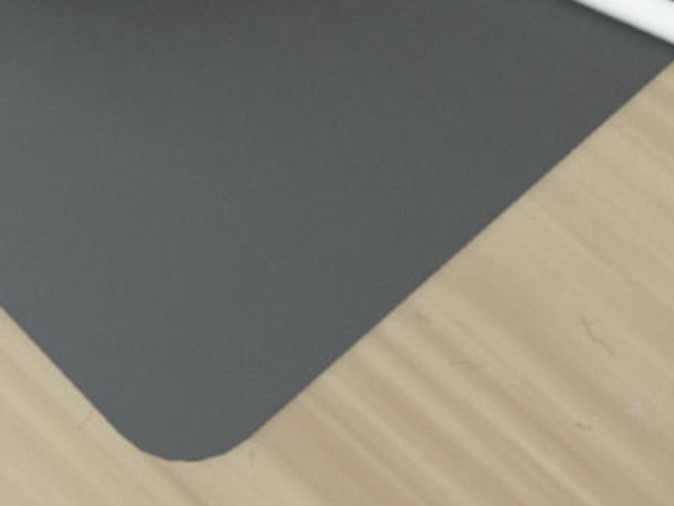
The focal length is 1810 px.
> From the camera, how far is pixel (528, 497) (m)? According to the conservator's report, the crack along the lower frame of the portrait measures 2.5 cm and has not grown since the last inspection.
0.262
